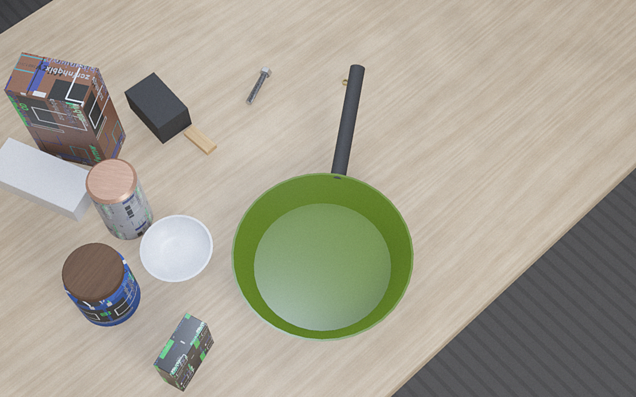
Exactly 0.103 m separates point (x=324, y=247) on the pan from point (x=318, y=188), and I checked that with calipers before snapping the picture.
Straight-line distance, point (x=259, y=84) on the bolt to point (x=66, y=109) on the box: 0.378 m.
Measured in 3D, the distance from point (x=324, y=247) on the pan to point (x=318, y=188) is 0.103 m.
